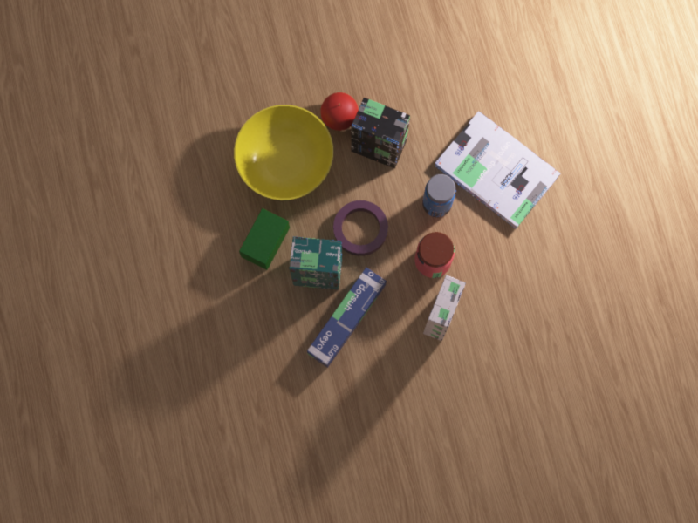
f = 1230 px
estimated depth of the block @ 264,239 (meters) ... 2.41
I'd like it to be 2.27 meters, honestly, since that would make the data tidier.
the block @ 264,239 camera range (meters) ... 2.41
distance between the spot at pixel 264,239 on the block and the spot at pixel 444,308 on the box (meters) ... 0.39
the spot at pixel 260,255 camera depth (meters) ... 2.41
